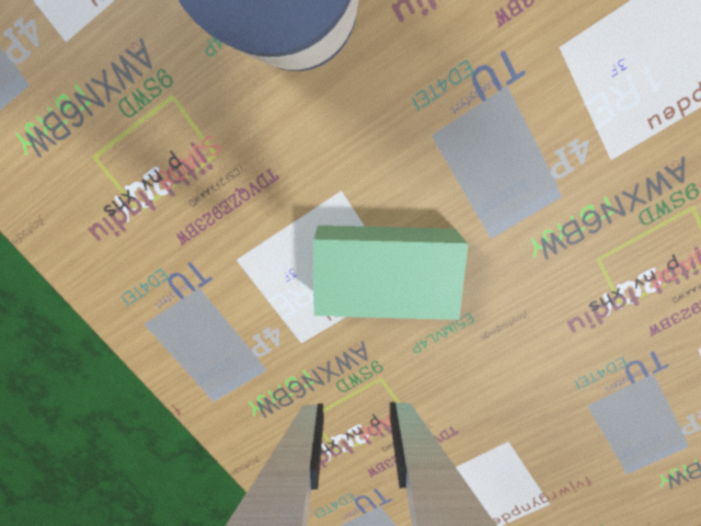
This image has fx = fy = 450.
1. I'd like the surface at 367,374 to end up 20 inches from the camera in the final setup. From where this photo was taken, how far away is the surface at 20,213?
Approximately 9.8 inches.
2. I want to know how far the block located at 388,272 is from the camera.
It's about 9 inches away.
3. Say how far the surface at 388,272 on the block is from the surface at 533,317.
About 4 inches apart.
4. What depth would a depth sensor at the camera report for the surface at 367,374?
Depth: 11.1 inches.
